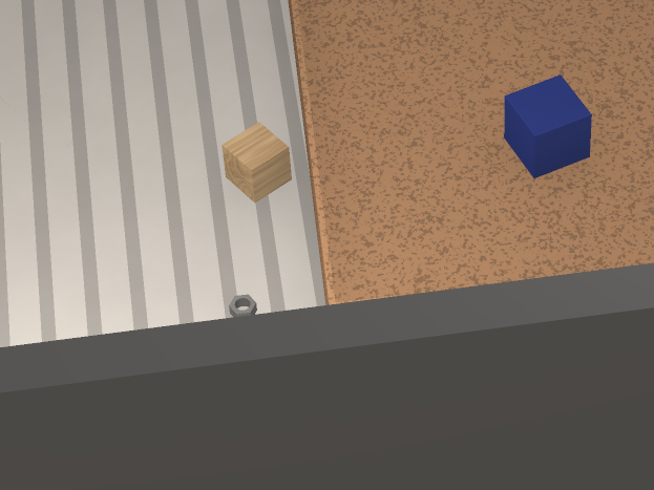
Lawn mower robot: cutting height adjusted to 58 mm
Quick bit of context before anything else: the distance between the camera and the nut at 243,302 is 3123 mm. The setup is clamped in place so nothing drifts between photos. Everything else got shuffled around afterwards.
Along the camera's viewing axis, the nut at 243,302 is 3123 mm out.
